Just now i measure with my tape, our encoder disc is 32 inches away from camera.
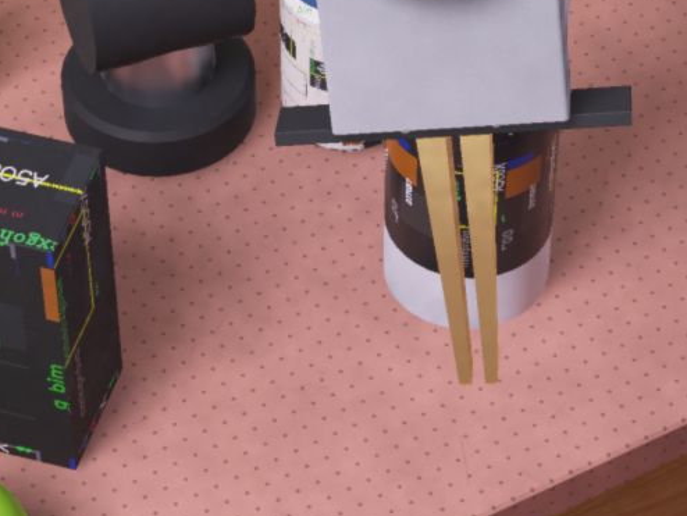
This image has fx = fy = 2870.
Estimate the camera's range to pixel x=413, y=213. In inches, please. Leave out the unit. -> 57.3
